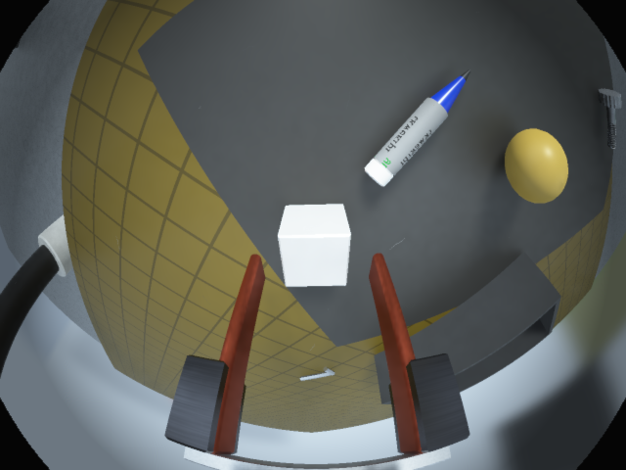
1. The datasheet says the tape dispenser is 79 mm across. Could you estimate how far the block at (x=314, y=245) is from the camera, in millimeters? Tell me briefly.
The depth is 124 mm.
